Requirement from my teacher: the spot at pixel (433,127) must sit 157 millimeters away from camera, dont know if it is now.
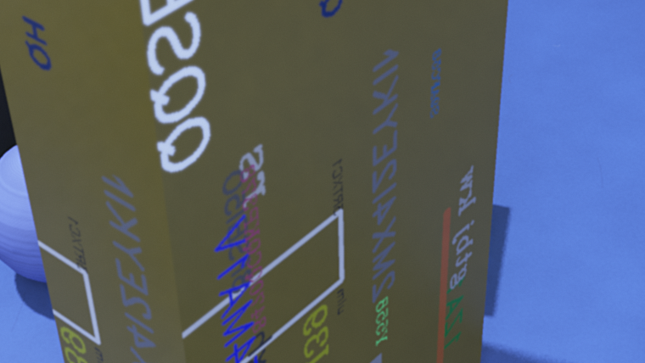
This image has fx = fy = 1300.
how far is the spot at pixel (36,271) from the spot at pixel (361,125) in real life Looks like 136 millimeters.
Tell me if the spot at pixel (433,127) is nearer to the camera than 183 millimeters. no
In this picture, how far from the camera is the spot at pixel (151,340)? Depth: 223 millimeters.
